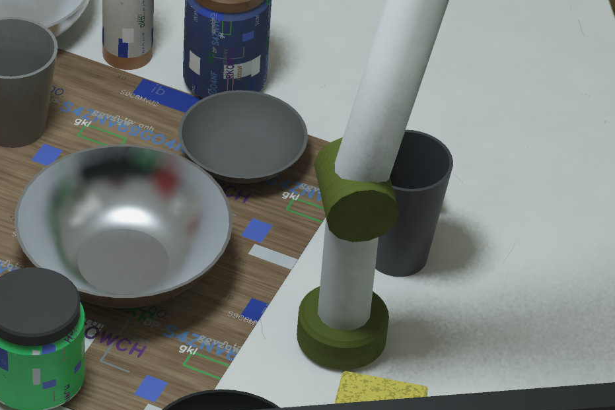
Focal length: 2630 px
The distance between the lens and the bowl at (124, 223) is 2.31 m.
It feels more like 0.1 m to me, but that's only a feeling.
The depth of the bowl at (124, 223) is 2.31 m.
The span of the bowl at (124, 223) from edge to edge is 0.19 m.
